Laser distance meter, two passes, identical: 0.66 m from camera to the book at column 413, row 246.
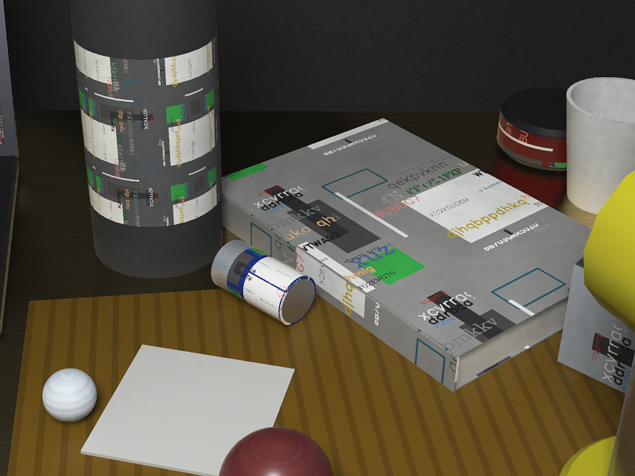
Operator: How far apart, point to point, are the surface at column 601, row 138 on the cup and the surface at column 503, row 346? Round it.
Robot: 0.18 m
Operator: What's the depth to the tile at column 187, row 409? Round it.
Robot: 0.57 m
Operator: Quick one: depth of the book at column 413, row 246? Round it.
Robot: 0.66 m
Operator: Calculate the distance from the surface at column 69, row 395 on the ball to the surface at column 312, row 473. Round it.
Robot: 0.14 m
